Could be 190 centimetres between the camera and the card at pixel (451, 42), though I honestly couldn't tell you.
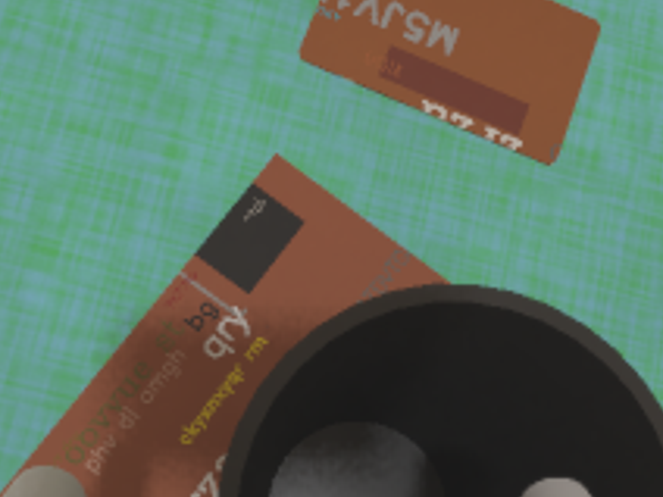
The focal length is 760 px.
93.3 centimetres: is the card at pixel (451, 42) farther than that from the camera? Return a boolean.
false
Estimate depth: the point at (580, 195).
24.3 centimetres
